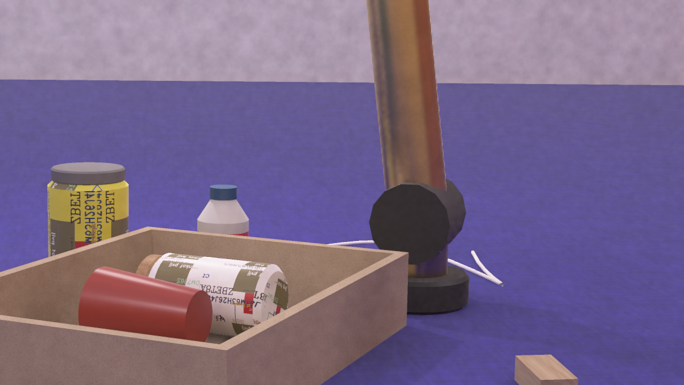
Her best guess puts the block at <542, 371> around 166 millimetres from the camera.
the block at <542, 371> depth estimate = 1090 millimetres
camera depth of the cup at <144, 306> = 1150 millimetres
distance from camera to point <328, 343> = 1124 millimetres
